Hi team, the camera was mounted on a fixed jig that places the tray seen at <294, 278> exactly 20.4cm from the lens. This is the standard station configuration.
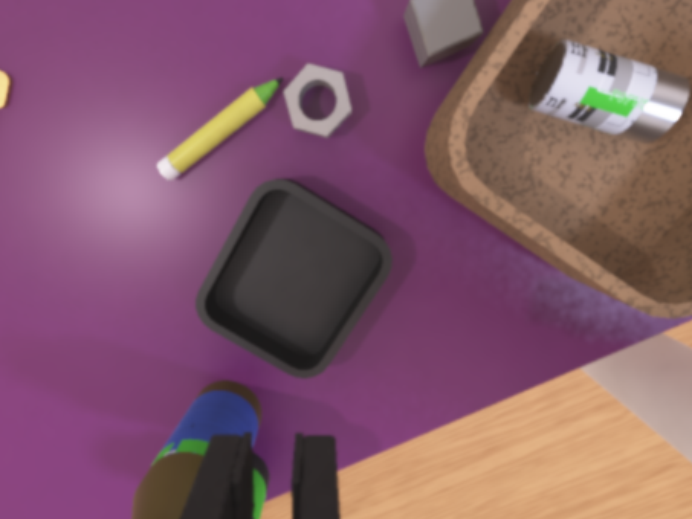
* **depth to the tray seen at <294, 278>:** 20.4cm
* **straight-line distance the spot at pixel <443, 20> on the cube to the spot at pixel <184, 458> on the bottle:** 18cm
